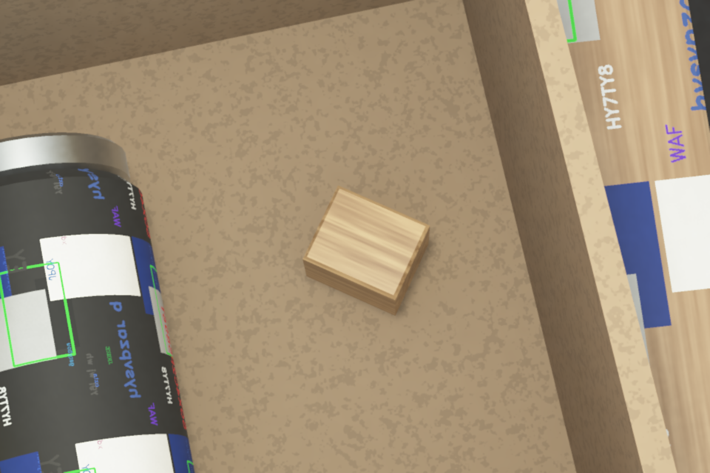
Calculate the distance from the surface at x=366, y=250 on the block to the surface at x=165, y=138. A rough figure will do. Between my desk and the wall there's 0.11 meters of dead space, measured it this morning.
Approximately 0.11 meters.
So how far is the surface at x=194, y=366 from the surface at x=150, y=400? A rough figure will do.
Approximately 0.08 meters.
